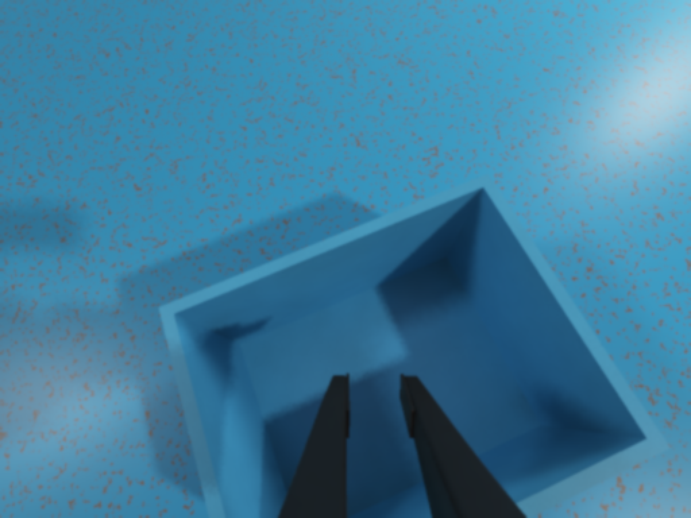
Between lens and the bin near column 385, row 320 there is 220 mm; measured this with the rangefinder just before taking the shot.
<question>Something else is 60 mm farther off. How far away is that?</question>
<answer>280 mm</answer>
